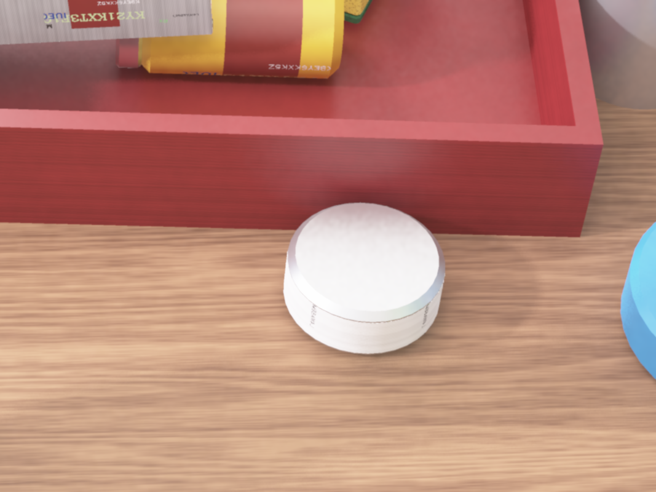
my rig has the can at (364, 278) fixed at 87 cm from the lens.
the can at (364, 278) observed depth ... 87 cm.
